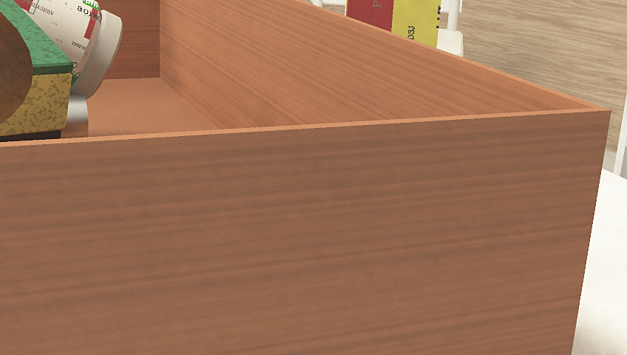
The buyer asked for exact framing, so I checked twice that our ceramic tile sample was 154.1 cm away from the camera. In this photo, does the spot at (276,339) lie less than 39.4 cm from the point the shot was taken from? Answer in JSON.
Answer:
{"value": true}
